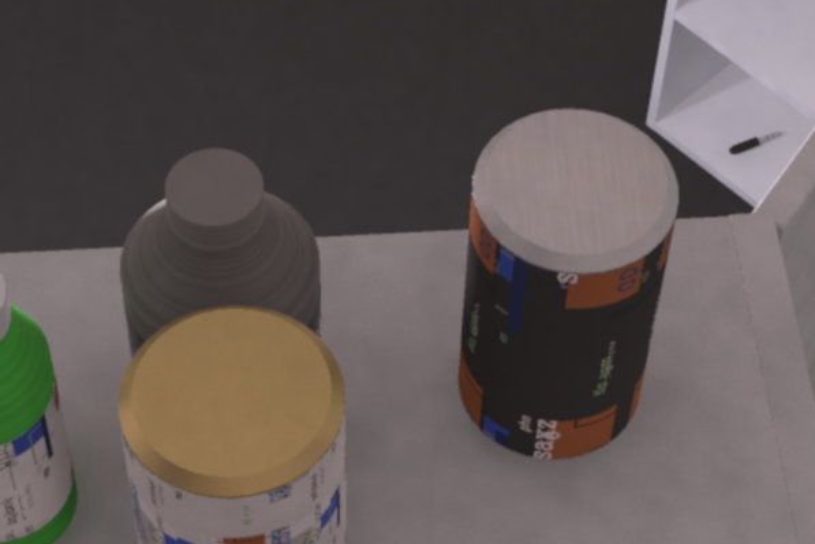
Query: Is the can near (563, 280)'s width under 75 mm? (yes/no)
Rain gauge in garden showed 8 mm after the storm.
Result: Yes
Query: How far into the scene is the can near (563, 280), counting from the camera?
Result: 676 mm
